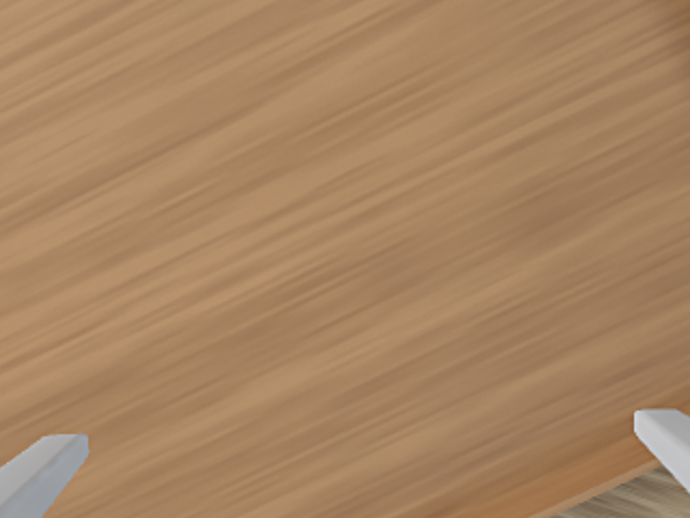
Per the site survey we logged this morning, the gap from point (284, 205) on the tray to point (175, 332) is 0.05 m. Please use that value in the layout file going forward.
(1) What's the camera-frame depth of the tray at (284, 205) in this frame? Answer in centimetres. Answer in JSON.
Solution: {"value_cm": 20.3}
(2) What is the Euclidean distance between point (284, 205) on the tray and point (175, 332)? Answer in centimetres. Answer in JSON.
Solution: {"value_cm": 5}
